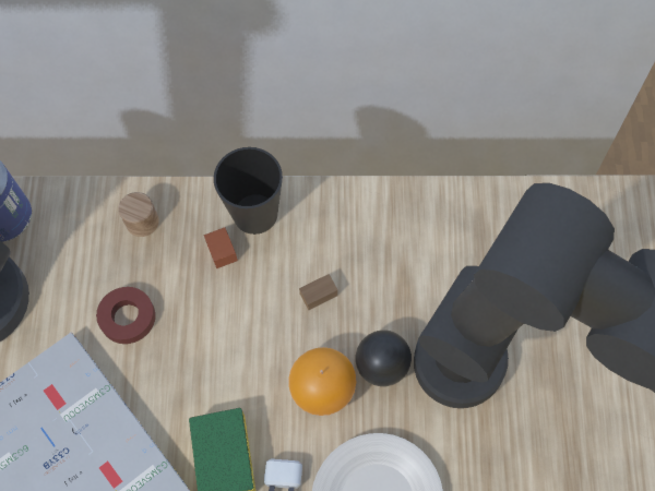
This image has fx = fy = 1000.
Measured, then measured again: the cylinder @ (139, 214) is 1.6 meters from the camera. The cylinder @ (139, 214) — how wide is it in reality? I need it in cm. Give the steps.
Depth = 160.0 cm, as given
Opposite edges: (123, 222), (153, 206)
Size in pixels = √((153 − 123)² + (222 − 206)²) = 34 px
Physical size = depth × size in pixels / focal length = 160.0 × 34 / 1000 = 5.4 cm
